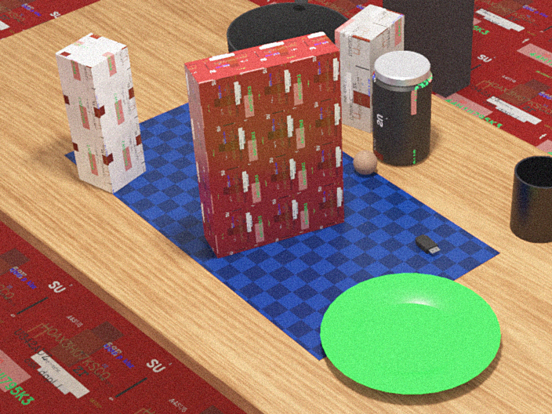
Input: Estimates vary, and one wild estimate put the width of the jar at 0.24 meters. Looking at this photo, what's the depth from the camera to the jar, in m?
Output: 1.79 meters
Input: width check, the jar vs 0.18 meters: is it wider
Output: No
